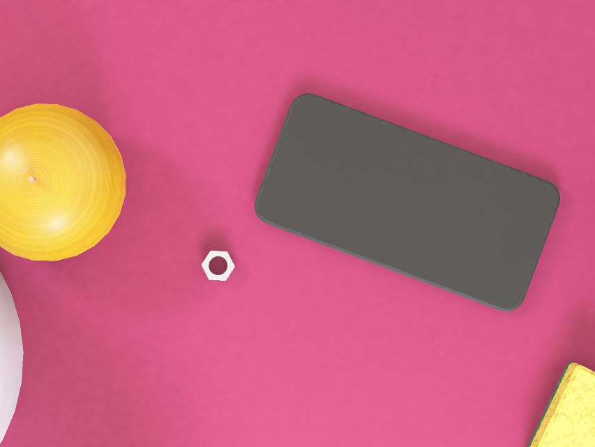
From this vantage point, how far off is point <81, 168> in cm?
Looks like 77.6 cm.
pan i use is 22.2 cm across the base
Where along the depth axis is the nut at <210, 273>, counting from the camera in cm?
83.9 cm or so.
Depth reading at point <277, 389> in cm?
Point <277, 389> sits about 84.7 cm away.
